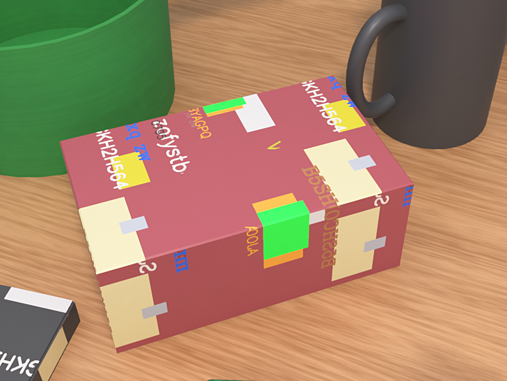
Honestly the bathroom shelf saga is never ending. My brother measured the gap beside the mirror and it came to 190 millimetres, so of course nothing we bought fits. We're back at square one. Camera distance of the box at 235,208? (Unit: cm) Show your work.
Actual size ~ 15.6 cm
Edge pixels: (87, 247), (396, 161)
Size in the image = sqrt((396 - 87)**2 + (247 - 161)**2) = 321 px
Focal length ~ 760 px
Distance = focal length * actual size / size in the image = 760 * 15.6 / 321 = 36.9 cm
